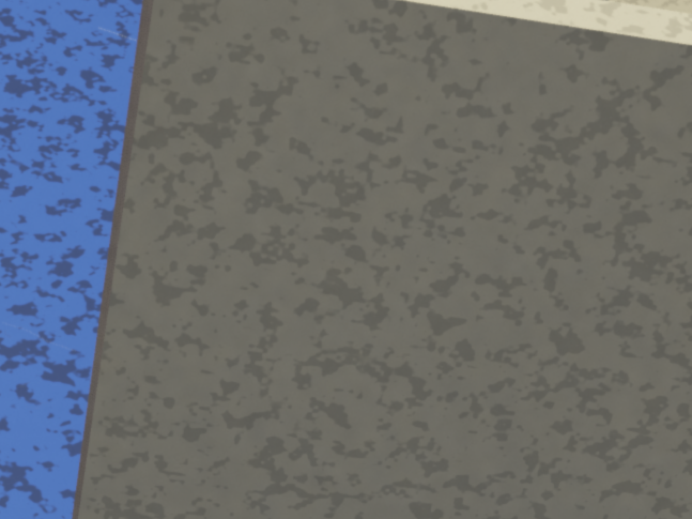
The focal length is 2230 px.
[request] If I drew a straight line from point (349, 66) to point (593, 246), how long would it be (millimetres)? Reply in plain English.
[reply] In the real scene, point (349, 66) and point (593, 246) are separated by 25 millimetres, point to point.
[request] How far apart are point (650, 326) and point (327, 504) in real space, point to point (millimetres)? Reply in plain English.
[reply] The distance from point (650, 326) to point (327, 504) is 33 millimetres.
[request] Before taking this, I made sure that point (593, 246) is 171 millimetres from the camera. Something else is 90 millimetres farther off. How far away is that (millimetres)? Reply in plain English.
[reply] That comes to 261 millimetres.
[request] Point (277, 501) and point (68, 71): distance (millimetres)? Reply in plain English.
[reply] The distance from point (277, 501) to point (68, 71) is 260 millimetres.
